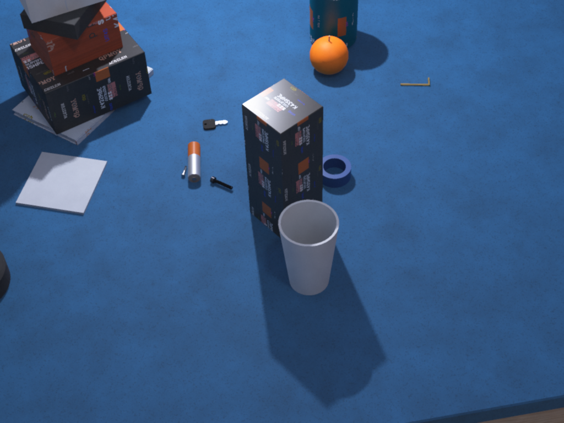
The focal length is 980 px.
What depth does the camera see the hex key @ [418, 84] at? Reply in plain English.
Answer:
Relative to the camera, the hex key @ [418, 84] sits at a depth of 1.51 m.
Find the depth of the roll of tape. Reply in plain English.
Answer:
The camera depth at the roll of tape is 1.4 m.
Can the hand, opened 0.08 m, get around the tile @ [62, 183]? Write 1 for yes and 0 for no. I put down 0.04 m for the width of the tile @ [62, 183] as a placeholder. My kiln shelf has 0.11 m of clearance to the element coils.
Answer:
0
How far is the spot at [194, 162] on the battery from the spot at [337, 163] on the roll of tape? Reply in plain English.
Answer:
The 3D distance between the spot at [194, 162] on the battery and the spot at [337, 163] on the roll of tape comes to 0.2 m.
